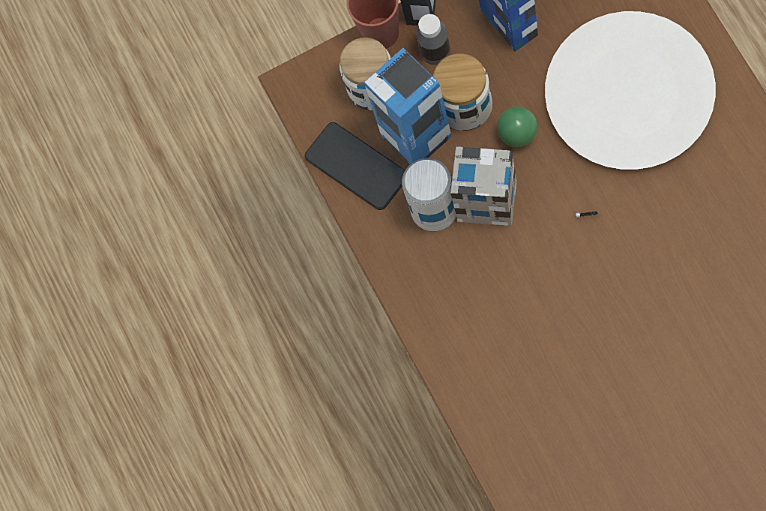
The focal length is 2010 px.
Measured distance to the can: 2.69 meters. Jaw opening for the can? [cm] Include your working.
Depth = 269.0 cm (as stated)
Edges: (407, 200), (450, 189)
Span in pixels = √((450 - 407)² + (200 - 189)²) = 44 px
Actual span = depth × span in pixels / focal length = 269.0 × 44 / 2010 = 5.9 cm
